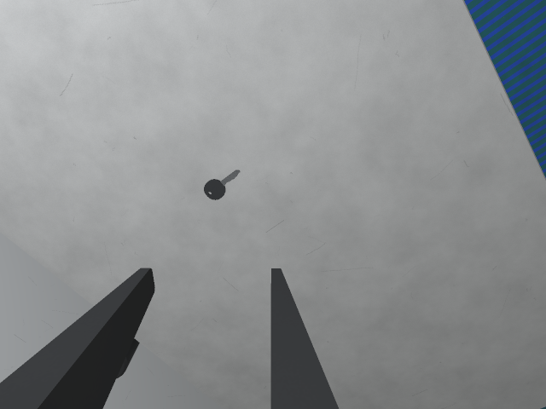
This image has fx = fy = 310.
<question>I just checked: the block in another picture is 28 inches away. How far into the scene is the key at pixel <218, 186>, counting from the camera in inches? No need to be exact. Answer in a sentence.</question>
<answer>It's roughly 14 inches from the lens.</answer>
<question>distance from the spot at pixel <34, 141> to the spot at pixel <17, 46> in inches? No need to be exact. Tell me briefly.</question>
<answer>roughly 4 inches</answer>
